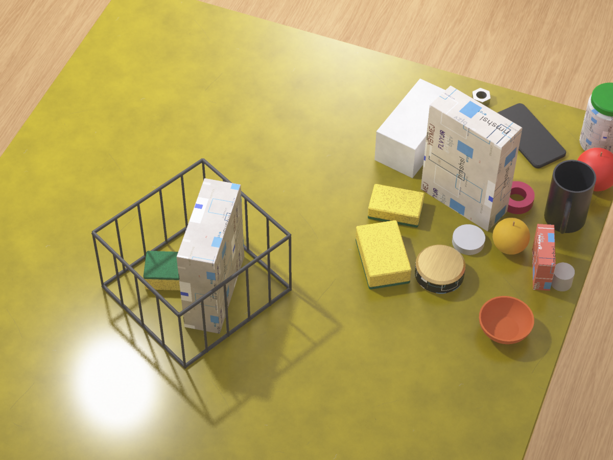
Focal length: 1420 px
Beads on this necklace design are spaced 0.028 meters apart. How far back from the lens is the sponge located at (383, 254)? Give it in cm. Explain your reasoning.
Physical size ≈ 11.7 cm
Opposite edges: (374, 223), (392, 286)
Size in the image = √((392 − 374)² + (286 − 223)²) = 66 px
Depth = focal length × physical size ÷ size in the image = 1420 × 11.7 ÷ 66 = 251.7 cm
